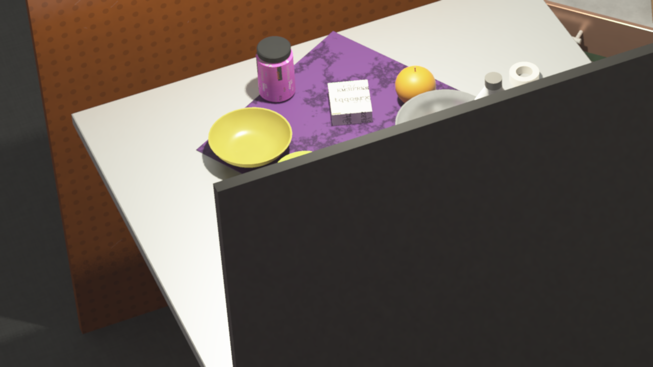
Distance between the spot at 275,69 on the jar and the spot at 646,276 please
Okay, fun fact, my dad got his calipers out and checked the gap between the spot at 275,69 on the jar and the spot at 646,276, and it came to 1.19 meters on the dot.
1.19 meters
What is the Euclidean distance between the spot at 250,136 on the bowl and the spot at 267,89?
0.15 meters
